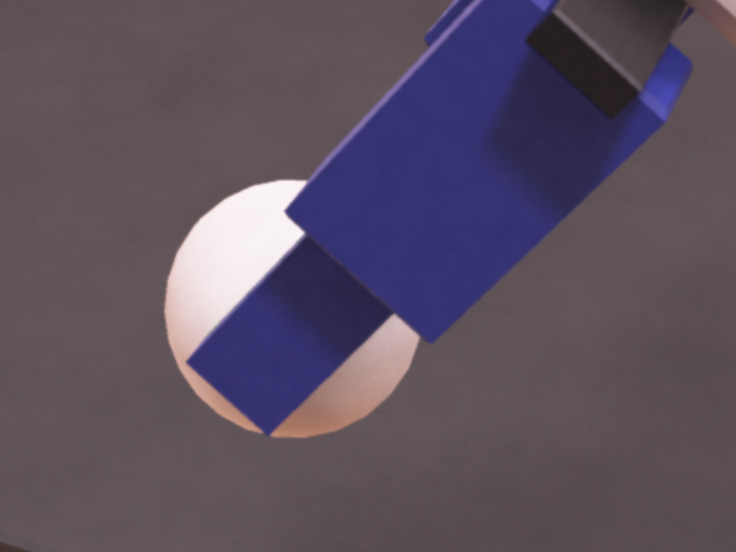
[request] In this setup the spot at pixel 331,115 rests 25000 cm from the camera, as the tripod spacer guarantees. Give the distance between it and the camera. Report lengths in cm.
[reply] Roughly 83.6 cm. The 25000 cm figure must have the wrong number or unit.
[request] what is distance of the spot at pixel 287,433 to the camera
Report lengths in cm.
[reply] Roughly 35.7 cm
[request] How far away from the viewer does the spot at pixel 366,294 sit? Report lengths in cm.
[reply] Roughly 32.2 cm
